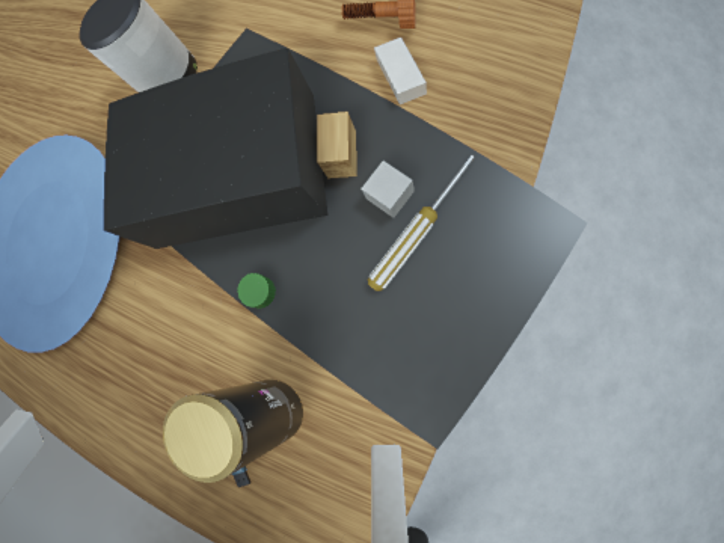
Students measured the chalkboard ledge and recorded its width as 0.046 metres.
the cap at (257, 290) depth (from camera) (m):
0.385
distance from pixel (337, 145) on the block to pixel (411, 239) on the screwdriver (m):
0.093
